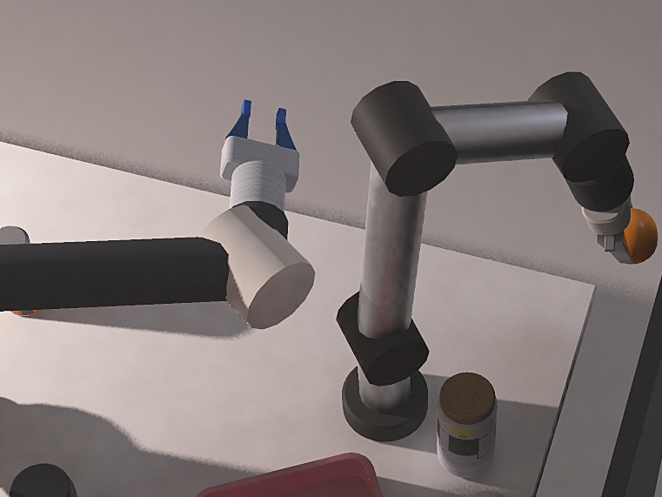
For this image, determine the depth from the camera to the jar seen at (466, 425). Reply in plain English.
Maybe 2.12 m.

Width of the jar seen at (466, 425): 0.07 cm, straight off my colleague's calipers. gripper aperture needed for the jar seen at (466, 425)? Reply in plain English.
It looks closer to 0.07 m, so I'd double-check that 0.07 cm.

